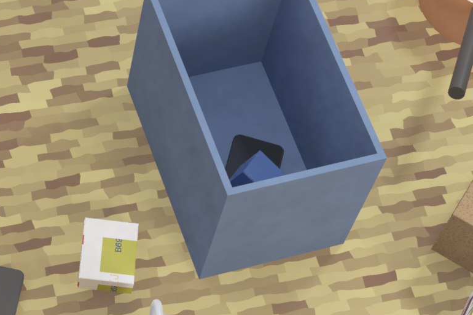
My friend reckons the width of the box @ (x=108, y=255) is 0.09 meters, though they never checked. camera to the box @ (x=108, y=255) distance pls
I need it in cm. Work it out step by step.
Real span ≈ 6.9 cm
Edges: (80, 252), (135, 258)
Apparent span = √((135 − 80)² + (258 − 252)²) = 55 px
Focal length ≈ 1530 px
Distance = focal length × real span / apparent span = 1530 × 6.9 / 55 = 191.9 cm
